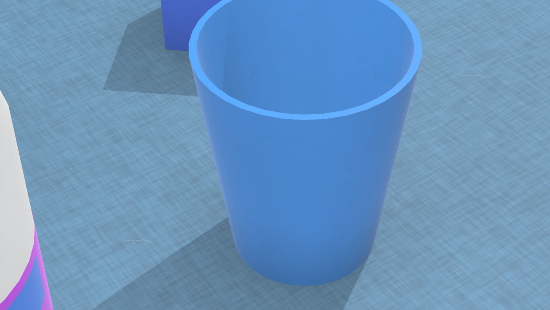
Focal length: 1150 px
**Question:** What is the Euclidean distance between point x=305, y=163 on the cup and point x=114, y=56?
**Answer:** 0.213 meters

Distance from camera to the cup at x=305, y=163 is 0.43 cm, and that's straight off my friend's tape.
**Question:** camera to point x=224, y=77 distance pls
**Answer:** 0.475 meters

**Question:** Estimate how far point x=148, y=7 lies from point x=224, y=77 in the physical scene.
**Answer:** 0.18 meters

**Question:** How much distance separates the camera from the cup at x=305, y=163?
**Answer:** Roughly 0.426 meters. The 0.43 cm figure must have the wrong number or unit.

